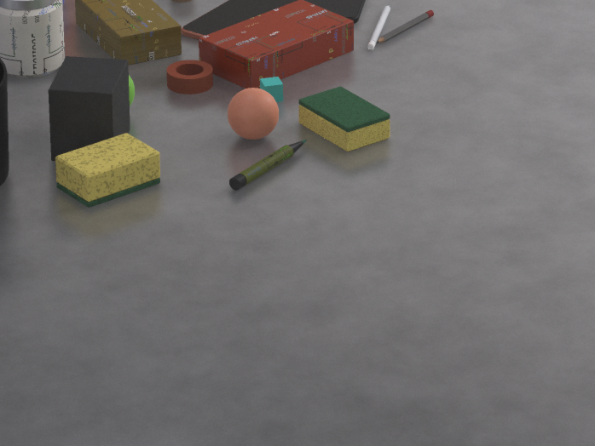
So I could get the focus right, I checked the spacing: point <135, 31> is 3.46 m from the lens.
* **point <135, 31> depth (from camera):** 3.46 m
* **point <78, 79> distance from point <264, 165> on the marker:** 0.22 m
